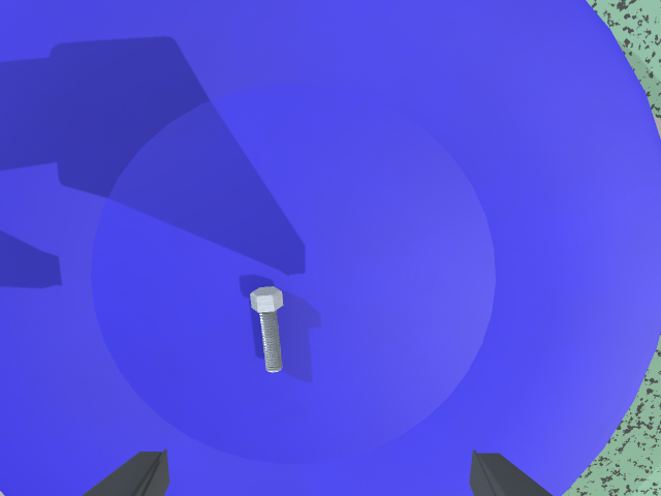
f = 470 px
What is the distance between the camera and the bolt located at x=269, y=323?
Approximately 159 millimetres
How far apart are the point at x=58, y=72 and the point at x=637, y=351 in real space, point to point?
Approximately 202 millimetres
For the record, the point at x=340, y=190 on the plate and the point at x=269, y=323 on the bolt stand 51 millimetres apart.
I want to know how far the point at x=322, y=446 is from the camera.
Approximately 183 millimetres
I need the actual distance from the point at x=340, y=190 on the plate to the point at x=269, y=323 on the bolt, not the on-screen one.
51 millimetres
